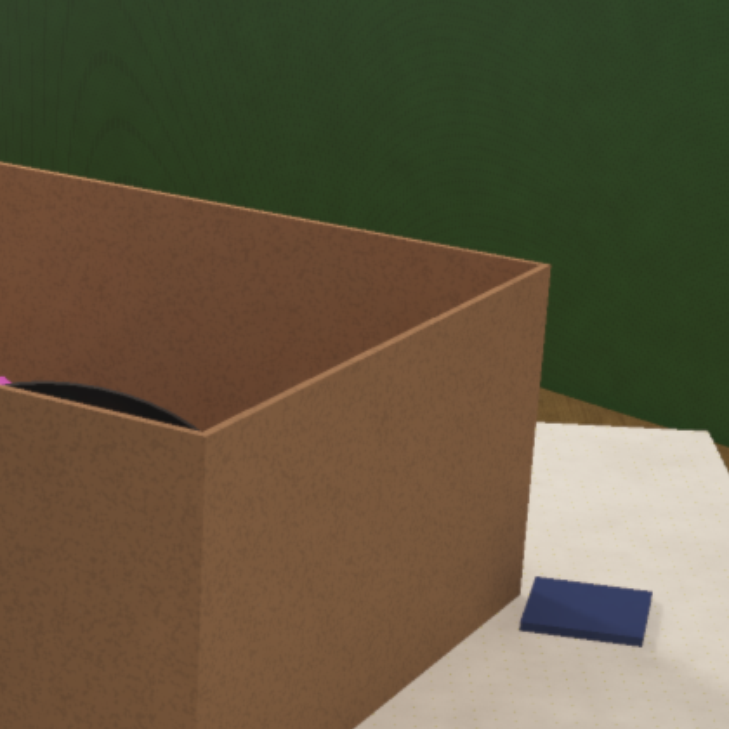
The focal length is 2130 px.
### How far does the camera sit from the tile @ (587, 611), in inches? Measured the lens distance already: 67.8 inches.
67.8

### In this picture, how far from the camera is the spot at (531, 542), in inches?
74.2

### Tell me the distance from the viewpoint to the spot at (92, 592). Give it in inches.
51.8

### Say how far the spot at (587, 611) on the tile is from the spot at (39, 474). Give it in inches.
22.6

